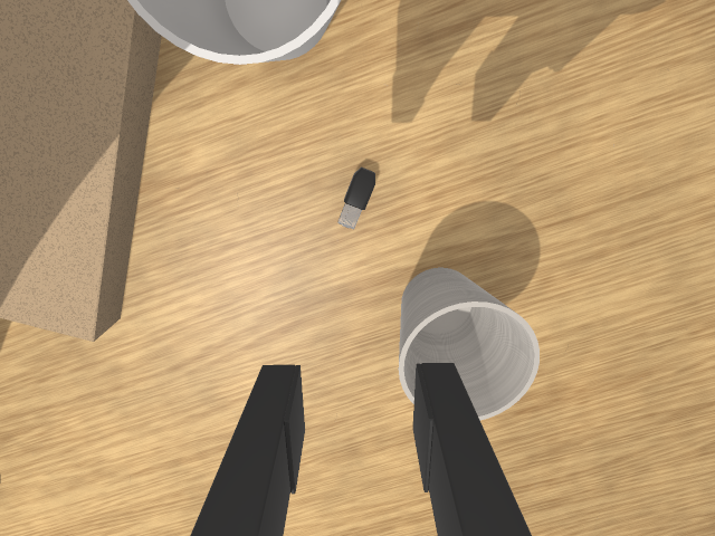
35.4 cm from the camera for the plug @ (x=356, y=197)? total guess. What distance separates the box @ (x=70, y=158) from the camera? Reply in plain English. Close to 22.8 cm.
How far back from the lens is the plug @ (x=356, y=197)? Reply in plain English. The depth is 26 cm.
